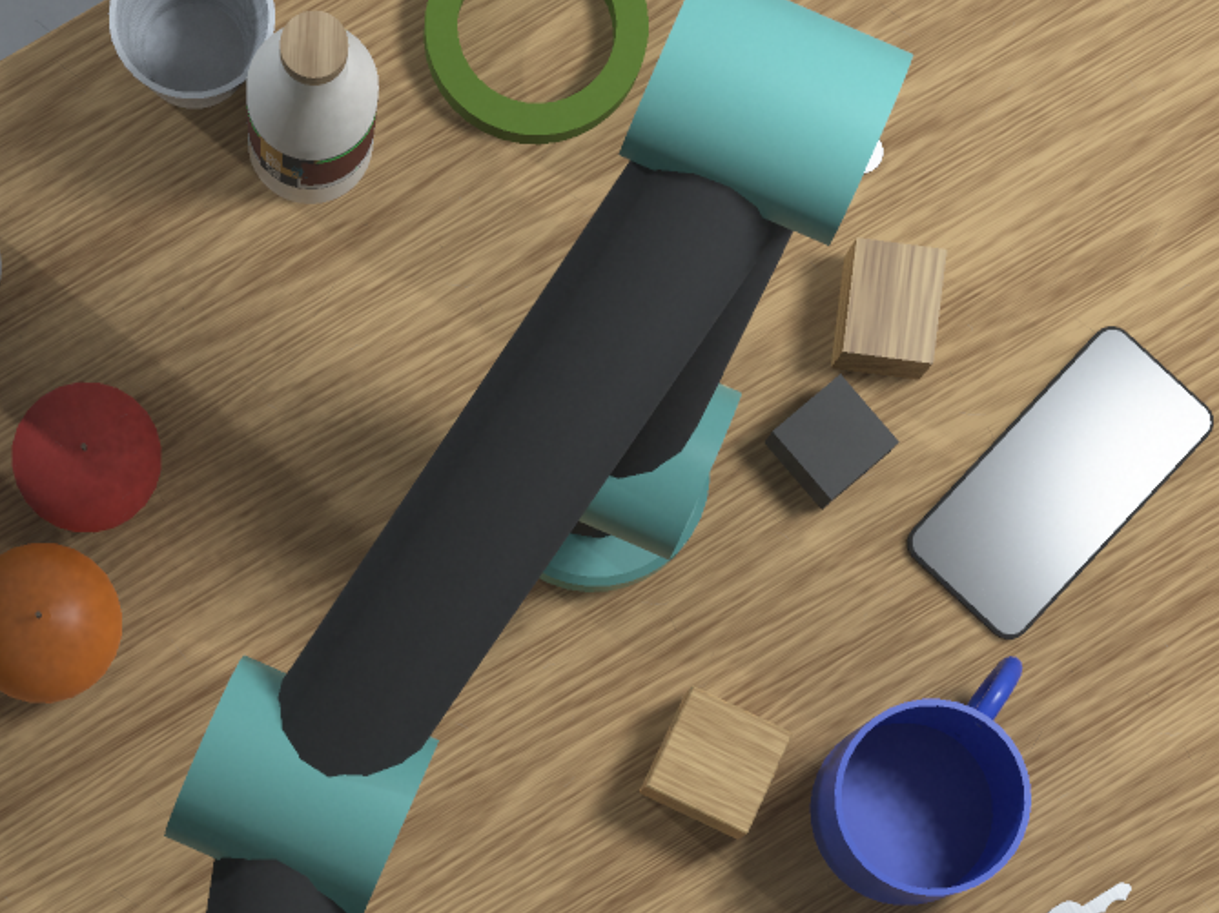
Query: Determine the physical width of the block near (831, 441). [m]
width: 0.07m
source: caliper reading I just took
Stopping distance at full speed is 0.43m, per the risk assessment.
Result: 0.07m
